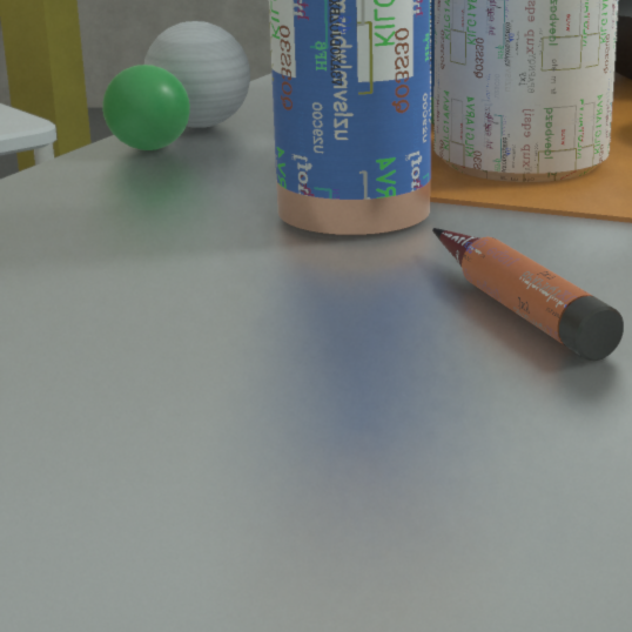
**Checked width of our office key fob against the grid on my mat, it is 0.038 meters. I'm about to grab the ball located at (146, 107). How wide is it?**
0.042 meters

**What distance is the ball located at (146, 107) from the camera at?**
0.611 meters

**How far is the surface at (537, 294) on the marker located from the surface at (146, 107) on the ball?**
0.28 meters

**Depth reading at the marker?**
0.418 meters

